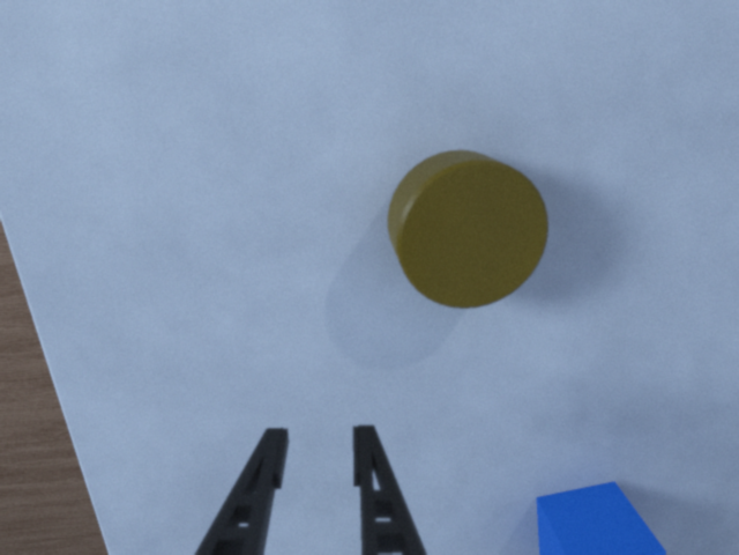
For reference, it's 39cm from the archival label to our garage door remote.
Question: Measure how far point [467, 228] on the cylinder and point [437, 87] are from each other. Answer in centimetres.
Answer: Straight line: 5cm.

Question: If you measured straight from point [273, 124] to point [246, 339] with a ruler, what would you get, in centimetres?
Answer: Estimated: 8.3cm.

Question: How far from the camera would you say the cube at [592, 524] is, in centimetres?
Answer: Around 21.9cm.

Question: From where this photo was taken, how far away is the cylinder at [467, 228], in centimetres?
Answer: Close to 15.5cm.

